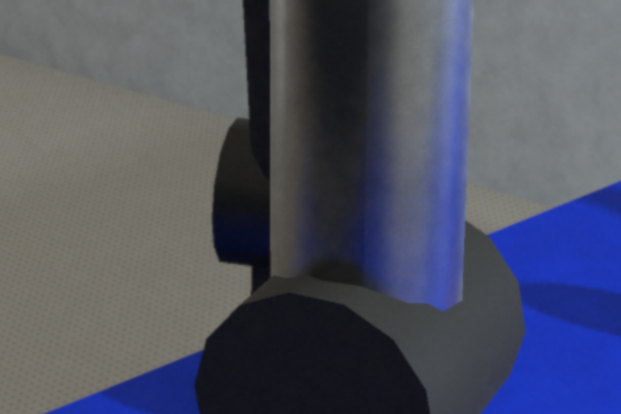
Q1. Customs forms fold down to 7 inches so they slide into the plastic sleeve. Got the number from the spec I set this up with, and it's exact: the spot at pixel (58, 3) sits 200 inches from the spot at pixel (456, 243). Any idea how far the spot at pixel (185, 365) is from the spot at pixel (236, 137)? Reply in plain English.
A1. Going straight from the spot at pixel (185, 365) to the spot at pixel (236, 137) covers 10 inches.

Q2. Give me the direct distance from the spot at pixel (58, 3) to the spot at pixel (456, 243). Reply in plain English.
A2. The 3D distance between the spot at pixel (58, 3) and the spot at pixel (456, 243) comes to 200 inches.

